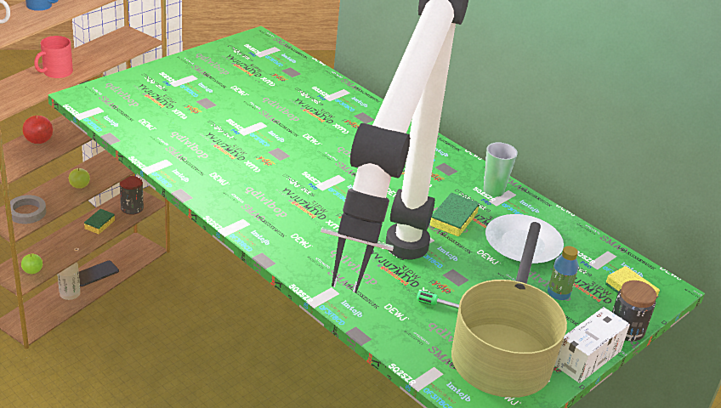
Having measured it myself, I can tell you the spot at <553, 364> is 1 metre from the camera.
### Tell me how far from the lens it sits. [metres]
1 metre.

